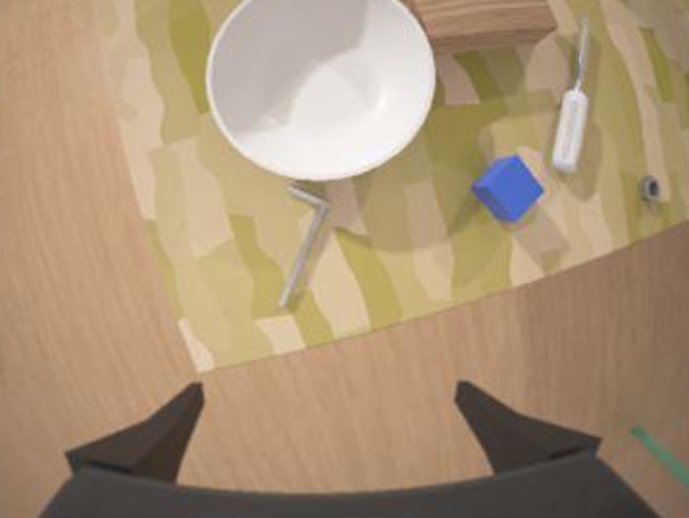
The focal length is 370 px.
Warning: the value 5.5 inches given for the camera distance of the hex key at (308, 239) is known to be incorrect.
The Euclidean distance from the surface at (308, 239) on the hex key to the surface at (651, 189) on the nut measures 11.3 inches.
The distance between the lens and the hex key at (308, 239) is 9 inches.
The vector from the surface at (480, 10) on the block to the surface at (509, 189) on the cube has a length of 4.5 inches.
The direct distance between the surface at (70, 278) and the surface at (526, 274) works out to 50.9 inches.
